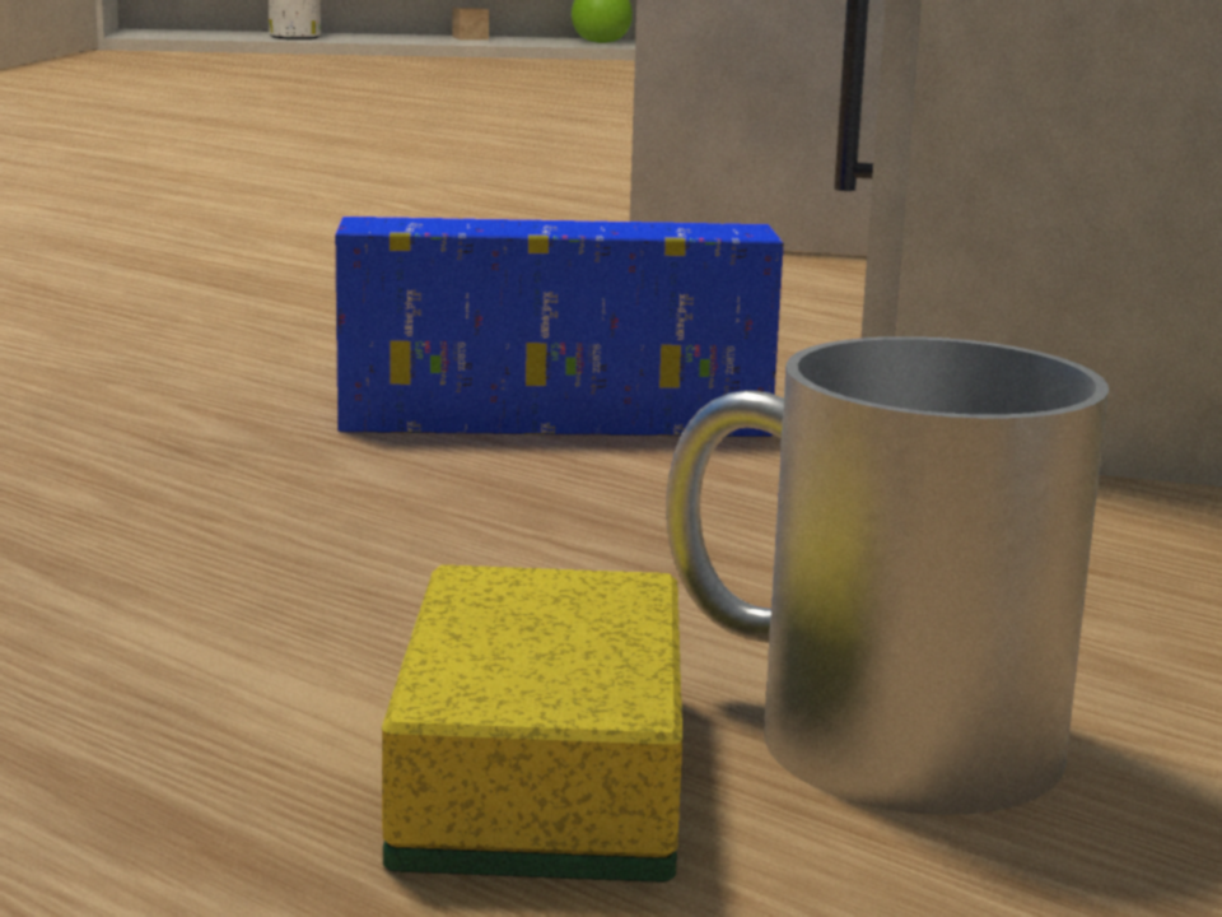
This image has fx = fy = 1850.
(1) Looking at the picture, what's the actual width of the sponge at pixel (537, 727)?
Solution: 0.07m
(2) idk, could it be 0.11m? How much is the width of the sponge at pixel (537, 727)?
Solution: 0.07m
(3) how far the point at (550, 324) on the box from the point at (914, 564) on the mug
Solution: 0.34m
